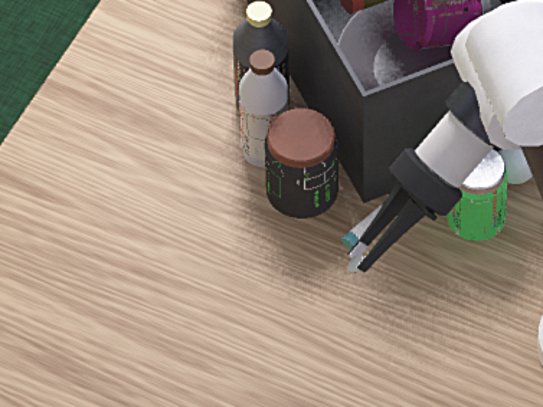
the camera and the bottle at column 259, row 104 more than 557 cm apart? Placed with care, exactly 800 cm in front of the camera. Yes.
